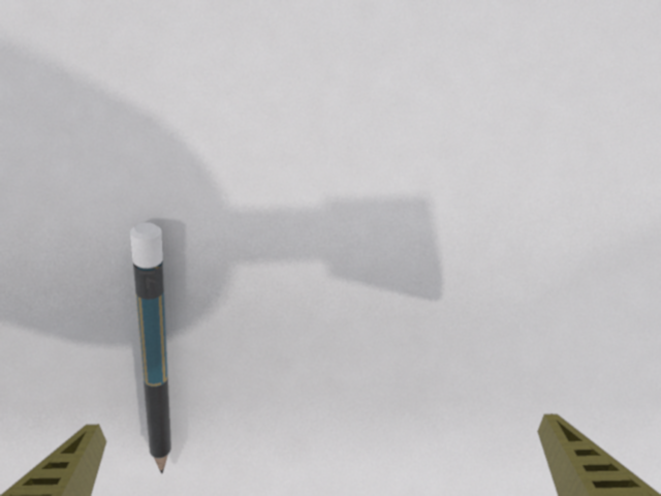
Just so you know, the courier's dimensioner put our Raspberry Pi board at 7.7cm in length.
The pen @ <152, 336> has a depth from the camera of 14.2cm.
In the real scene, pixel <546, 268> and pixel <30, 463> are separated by 18.9cm, point to point.
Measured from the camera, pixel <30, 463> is 18.4cm away.
